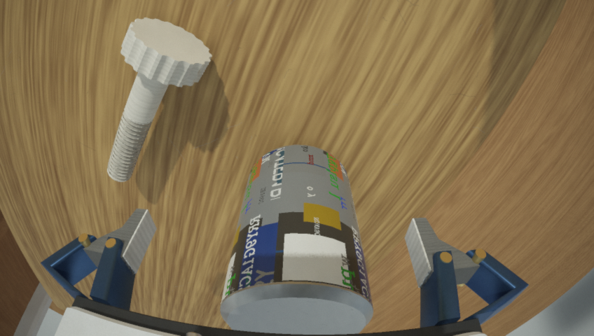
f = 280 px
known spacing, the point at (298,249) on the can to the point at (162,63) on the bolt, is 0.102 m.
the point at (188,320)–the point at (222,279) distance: 0.167 m.
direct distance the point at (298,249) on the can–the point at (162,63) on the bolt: 0.102 m.
